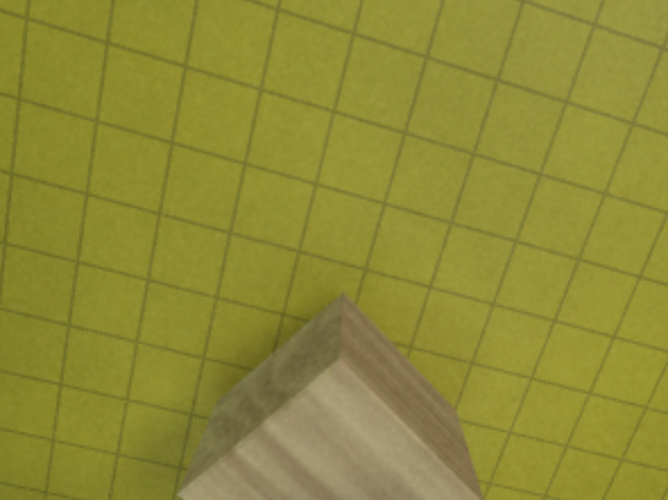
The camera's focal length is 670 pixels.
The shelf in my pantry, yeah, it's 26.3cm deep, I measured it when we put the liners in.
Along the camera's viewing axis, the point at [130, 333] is 23.5cm out.
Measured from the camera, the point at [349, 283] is 22.8cm away.
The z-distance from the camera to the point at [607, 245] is 22.2cm.
